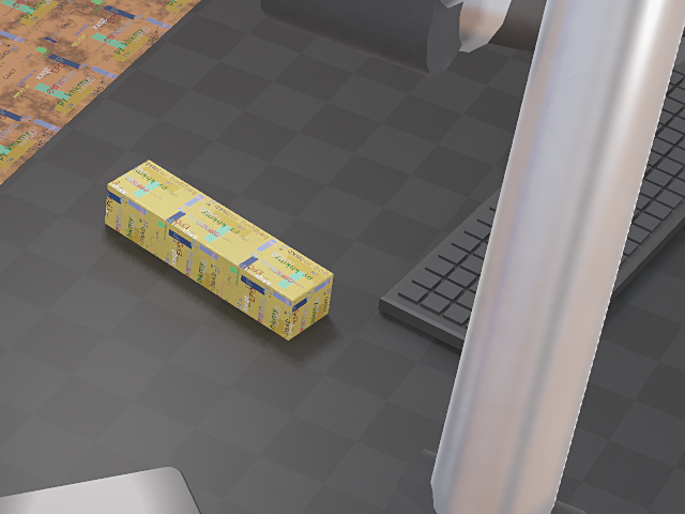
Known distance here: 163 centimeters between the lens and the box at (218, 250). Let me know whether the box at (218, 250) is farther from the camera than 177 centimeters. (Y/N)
N.

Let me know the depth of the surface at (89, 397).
156 centimeters.

